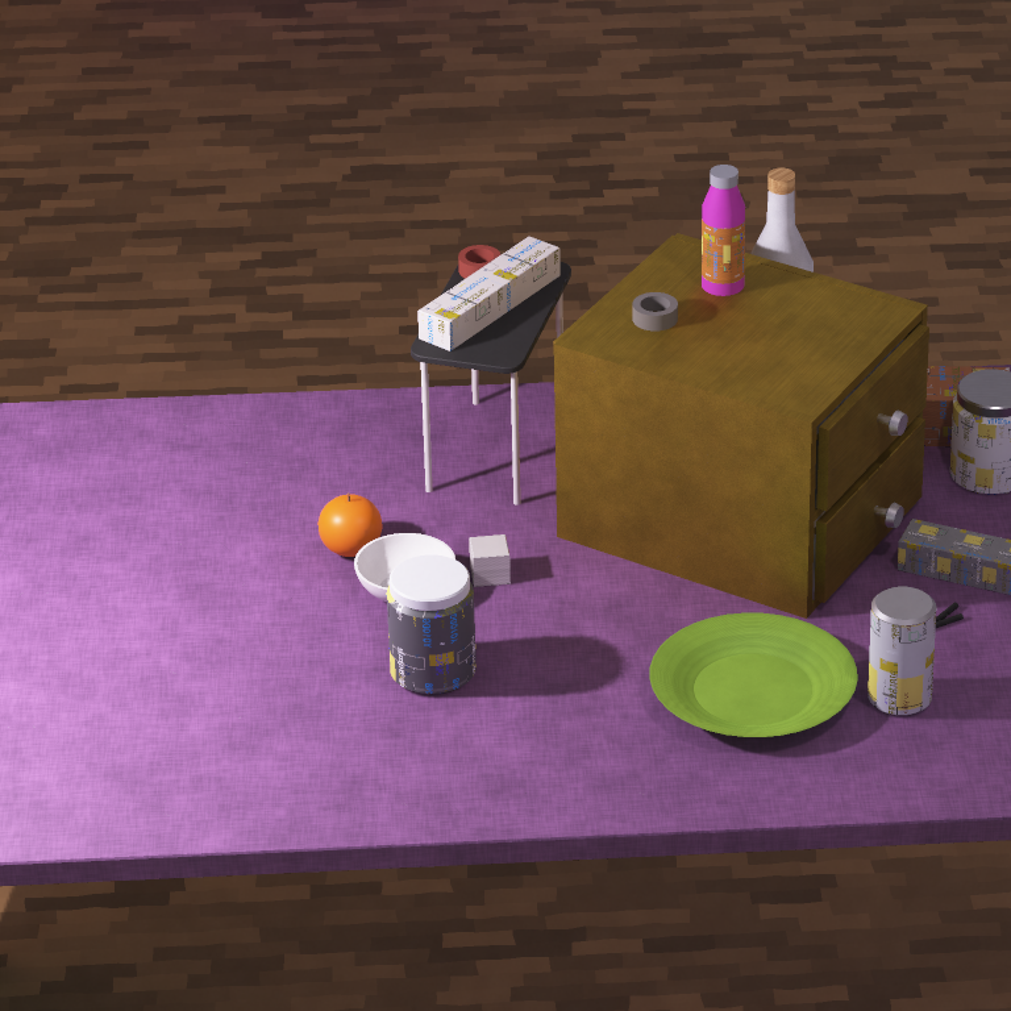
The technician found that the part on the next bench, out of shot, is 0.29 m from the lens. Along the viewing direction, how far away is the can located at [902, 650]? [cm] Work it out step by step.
Physical size ≈ 6.4 cm
Edge pixels: (870, 650), (934, 652)
Size in the image = √((934 - 870)² + (652 - 650)²) = 64 px
Focal length ≈ 3980 px
Depth = focal length × physical size / size in the image = 3980 × 6.4 / 64 = 398.0 cm
